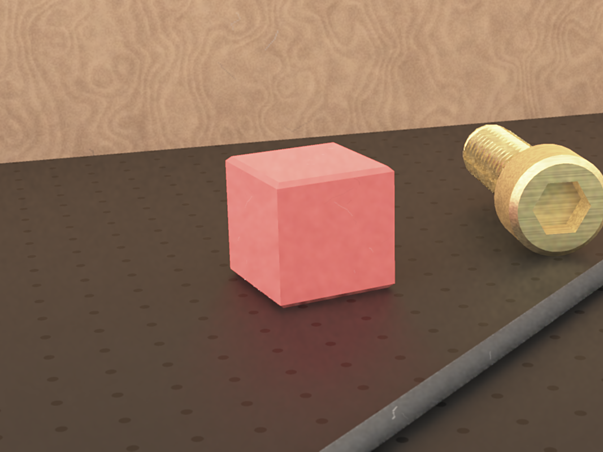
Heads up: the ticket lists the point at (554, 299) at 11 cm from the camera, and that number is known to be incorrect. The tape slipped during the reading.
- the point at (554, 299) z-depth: 32 cm
